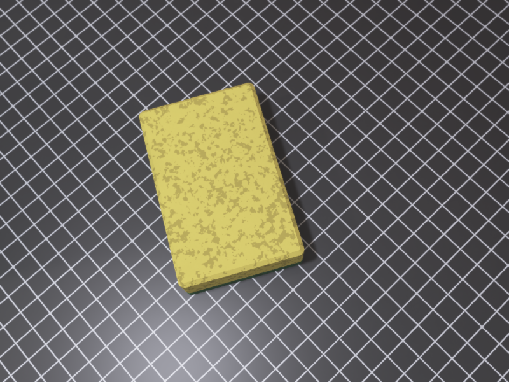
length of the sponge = 9.8 cm
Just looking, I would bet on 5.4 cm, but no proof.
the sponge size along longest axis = 9.8 cm
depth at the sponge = 29.1 cm
